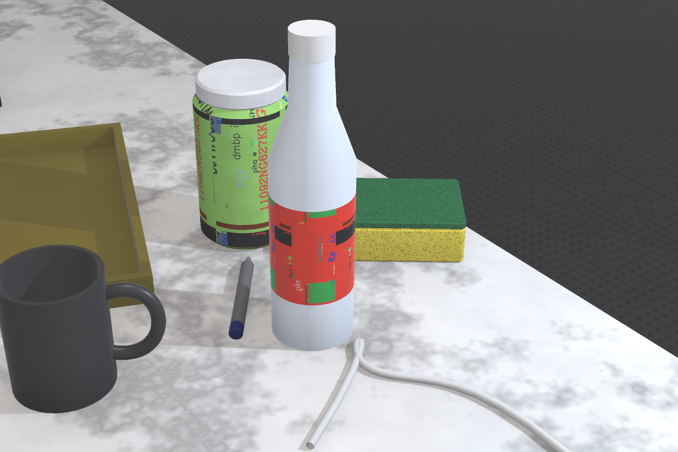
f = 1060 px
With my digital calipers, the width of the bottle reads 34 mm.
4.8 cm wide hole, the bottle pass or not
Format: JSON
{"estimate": true}
